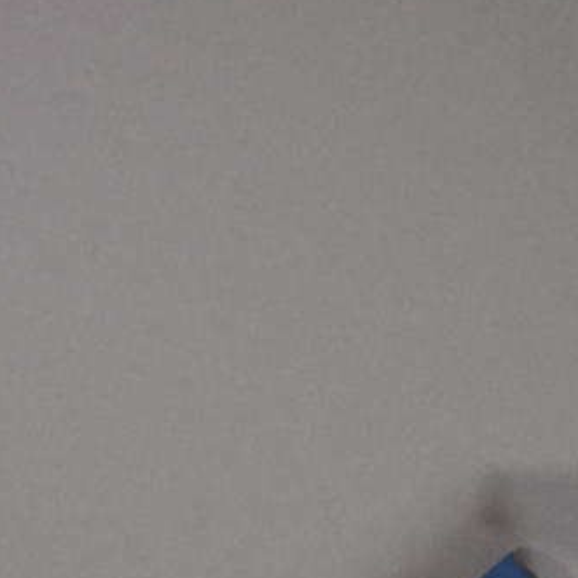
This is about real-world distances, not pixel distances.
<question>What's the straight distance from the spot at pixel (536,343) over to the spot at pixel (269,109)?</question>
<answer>About 106 mm</answer>
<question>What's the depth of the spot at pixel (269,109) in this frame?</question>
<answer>About 233 mm</answer>
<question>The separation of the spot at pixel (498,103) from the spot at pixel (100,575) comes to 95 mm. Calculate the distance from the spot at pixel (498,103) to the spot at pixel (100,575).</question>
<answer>95 mm</answer>
